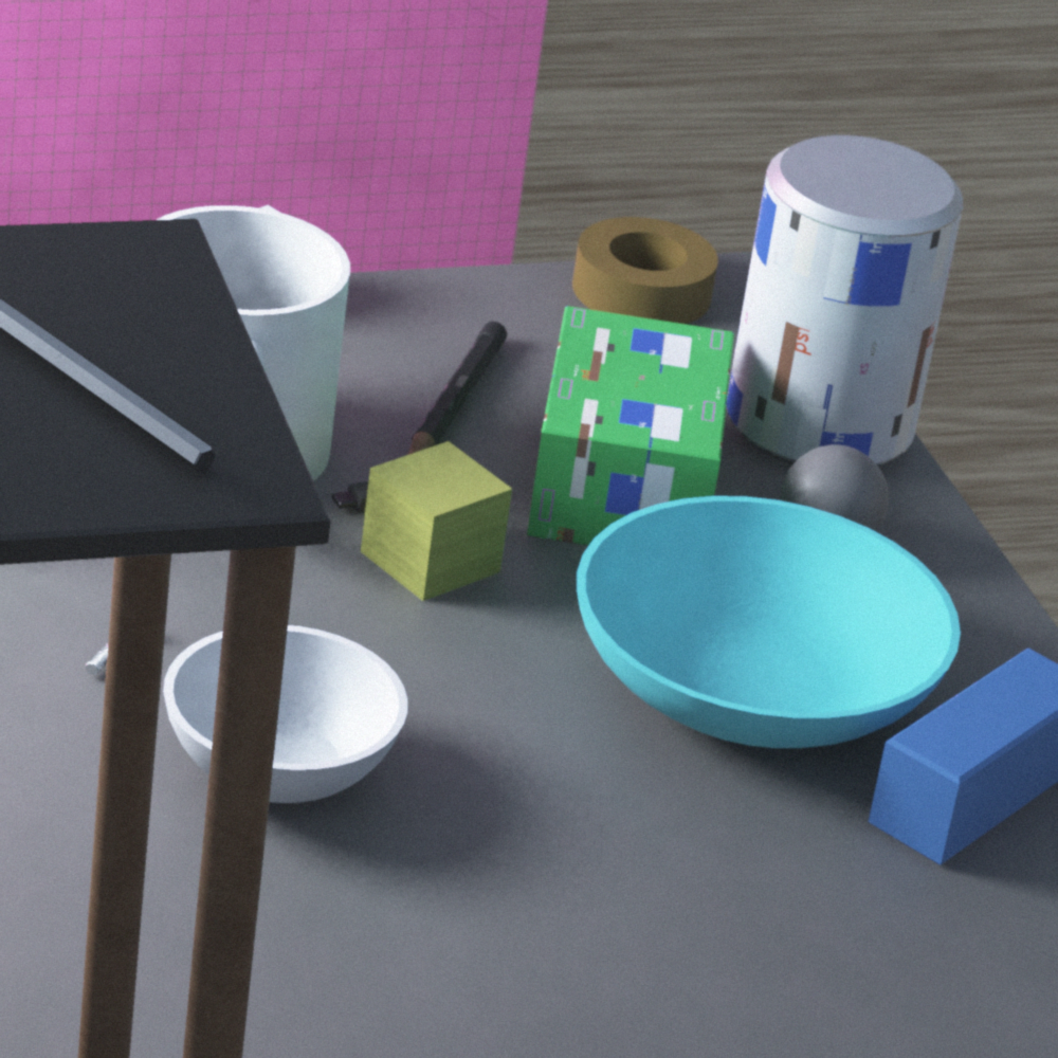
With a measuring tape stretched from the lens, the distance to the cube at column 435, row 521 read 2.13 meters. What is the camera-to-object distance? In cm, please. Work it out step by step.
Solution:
Distance ≈ 213.0 cm (as stated)
So the depth is 213.0 cm.
